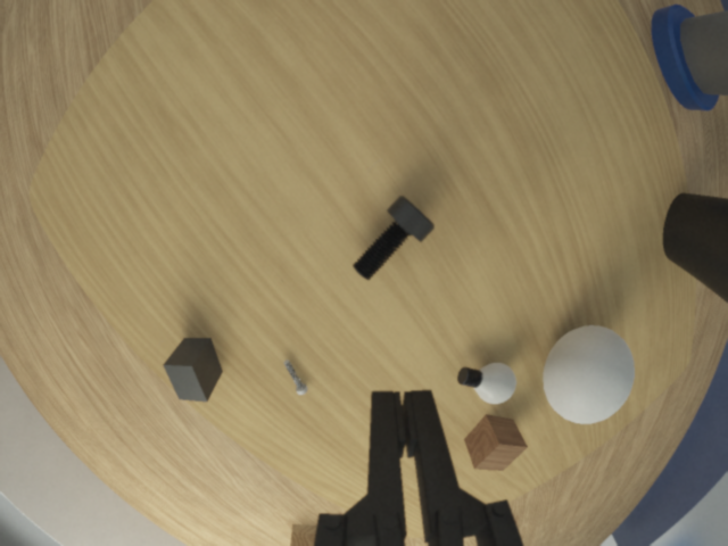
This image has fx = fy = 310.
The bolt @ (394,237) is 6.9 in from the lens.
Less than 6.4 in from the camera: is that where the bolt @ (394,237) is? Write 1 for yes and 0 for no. 0
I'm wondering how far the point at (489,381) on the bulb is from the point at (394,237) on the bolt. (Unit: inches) 5.2 in
